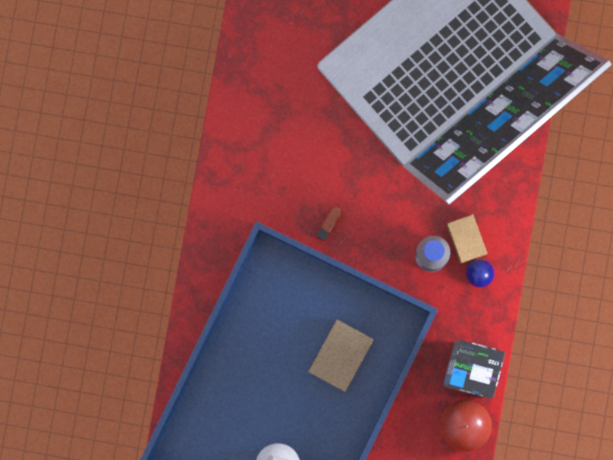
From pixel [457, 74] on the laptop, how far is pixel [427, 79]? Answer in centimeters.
5

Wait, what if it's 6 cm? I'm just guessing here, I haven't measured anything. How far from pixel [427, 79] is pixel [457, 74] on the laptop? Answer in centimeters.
5

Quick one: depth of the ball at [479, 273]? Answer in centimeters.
301

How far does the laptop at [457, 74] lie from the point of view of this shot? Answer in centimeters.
306

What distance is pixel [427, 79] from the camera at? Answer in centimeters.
306

